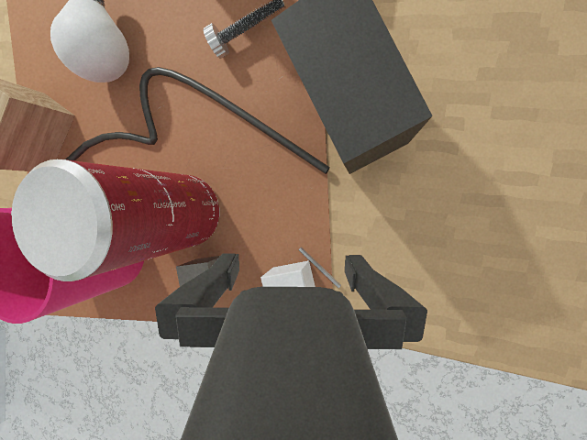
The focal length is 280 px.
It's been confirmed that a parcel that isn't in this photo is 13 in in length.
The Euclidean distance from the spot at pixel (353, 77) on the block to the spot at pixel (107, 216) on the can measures 5.8 in.
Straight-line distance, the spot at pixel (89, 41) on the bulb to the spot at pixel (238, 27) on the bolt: 4.6 in.
